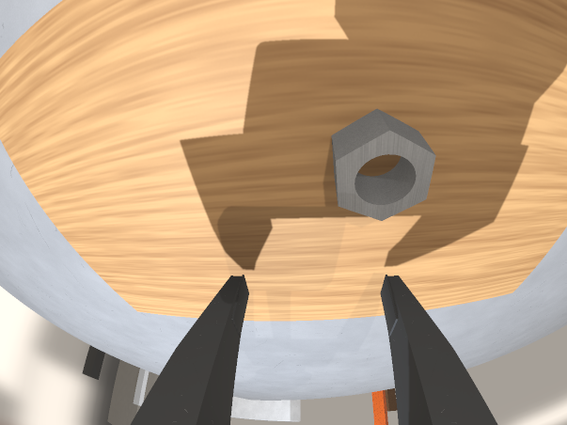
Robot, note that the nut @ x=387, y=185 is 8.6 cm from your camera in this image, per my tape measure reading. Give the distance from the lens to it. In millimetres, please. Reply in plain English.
The range from the camera to the nut @ x=387, y=185 is 86 mm.
